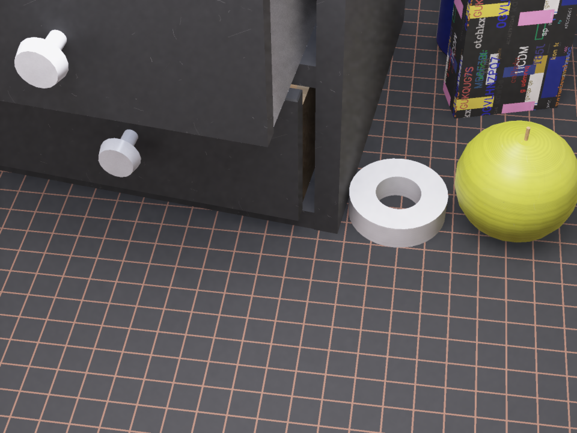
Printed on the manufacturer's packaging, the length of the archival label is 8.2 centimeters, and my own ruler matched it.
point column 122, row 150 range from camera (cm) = 65.7
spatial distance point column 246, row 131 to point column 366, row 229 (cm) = 17.6
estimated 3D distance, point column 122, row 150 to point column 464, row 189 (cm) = 22.5
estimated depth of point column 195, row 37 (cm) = 52.2
